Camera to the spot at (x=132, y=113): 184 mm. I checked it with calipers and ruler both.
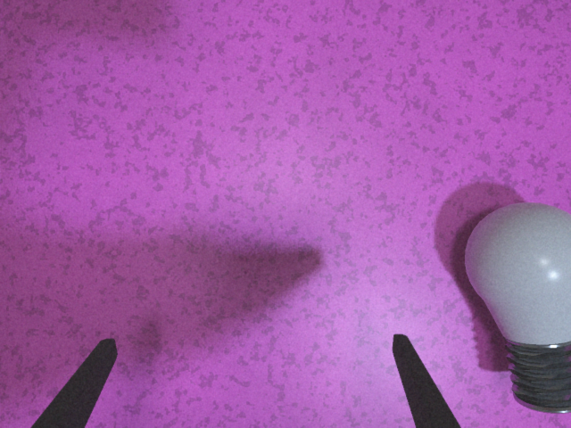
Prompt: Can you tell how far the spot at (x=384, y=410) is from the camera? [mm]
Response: 185 mm

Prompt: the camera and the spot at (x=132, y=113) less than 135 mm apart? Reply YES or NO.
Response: NO

